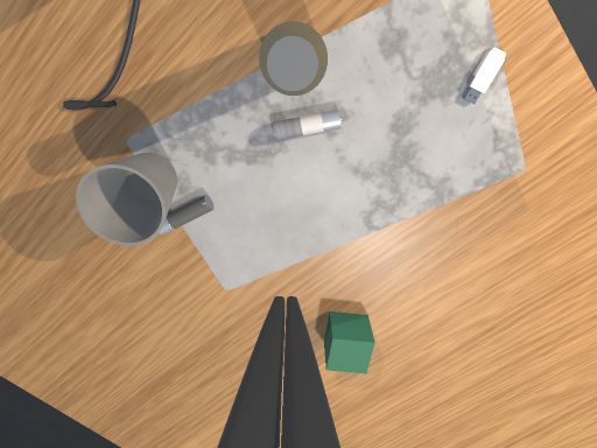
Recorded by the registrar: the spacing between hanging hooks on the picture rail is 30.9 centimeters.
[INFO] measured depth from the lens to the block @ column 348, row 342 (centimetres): 44.8
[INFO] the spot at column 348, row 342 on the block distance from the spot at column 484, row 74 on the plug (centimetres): 31.1
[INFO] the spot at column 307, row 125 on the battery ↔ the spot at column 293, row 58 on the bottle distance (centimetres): 14.6
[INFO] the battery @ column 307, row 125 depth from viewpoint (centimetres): 37.1
